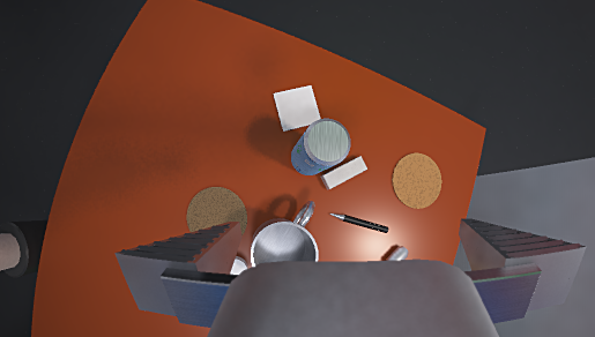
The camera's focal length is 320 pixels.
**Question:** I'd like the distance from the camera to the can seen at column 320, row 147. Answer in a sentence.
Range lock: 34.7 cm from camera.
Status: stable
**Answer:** It's 34.7 cm away.

